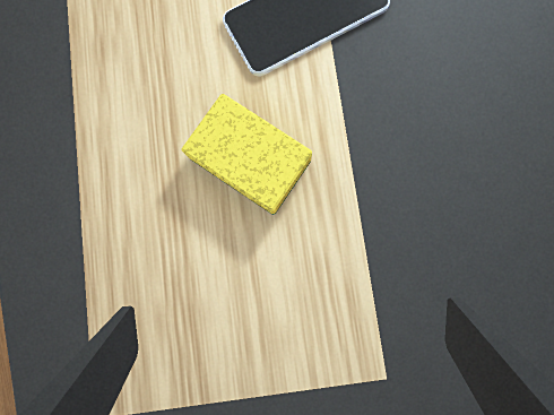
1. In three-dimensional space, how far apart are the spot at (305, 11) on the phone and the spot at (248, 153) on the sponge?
15.5 cm
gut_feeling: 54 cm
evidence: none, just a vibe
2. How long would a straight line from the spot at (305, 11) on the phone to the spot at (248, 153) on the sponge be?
15.5 cm
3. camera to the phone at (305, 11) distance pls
42.1 cm
